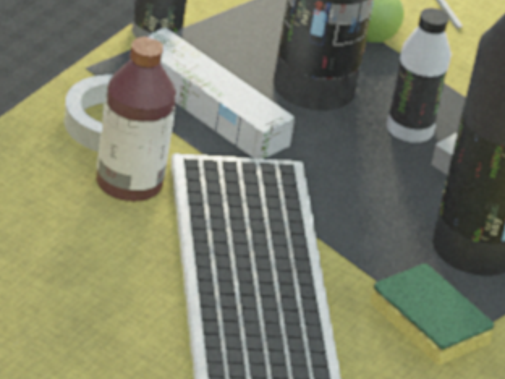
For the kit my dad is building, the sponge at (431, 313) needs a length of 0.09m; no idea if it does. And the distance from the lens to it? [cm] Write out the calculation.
Actual span ≈ 10.6 cm
Opposite edges: (392, 277), (472, 350)
Apparent span = √((472 − 392)² + (350 − 277)²) = 108 px
Focal length ≈ 2410 px
Distance from the camera = focal length × actual span / apparent span = 2410 × 10.6 / 108 = 236.5 cm
